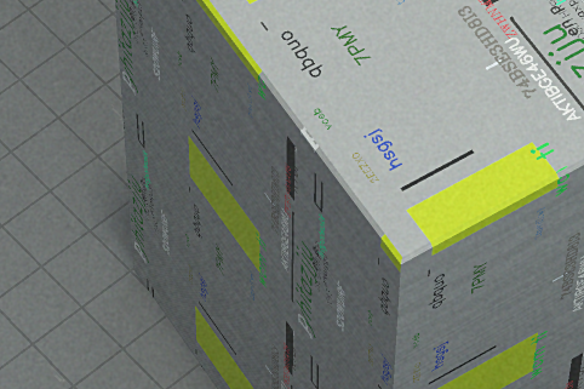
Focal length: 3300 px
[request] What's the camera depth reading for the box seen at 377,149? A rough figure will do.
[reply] 59 centimetres
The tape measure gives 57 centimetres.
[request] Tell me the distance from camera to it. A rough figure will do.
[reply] 57 centimetres
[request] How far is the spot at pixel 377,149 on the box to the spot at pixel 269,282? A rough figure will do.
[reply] 7 centimetres
